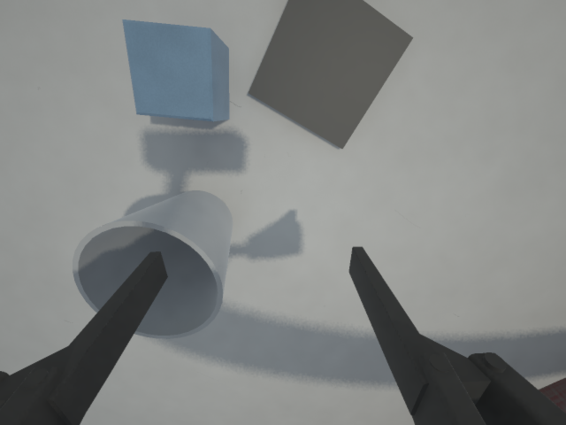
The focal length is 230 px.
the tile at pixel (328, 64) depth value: 0.157 metres.
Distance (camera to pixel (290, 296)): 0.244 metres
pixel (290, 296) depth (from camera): 0.244 metres.
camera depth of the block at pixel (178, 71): 0.126 metres.
